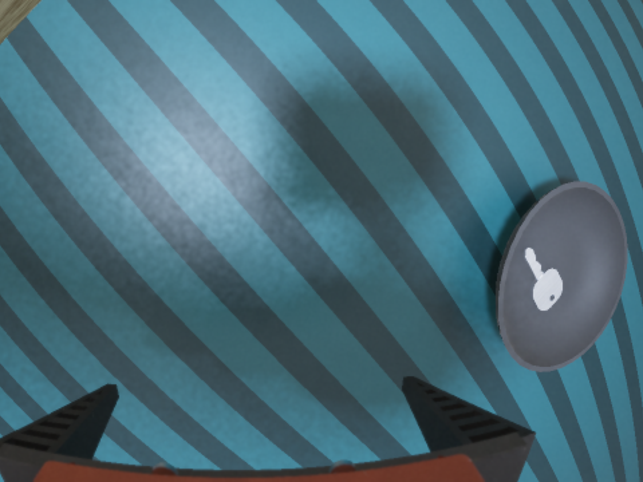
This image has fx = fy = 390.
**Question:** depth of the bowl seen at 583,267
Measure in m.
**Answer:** about 0.199 meters

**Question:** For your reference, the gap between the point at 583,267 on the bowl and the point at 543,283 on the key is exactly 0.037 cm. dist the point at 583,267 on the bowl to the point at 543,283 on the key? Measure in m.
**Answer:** It looks closer to 0.037 meters, so I'd double-check that 0.037 cm.

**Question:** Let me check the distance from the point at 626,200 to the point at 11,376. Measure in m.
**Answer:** about 0.393 meters

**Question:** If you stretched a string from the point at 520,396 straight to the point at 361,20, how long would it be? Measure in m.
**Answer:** about 0.234 meters

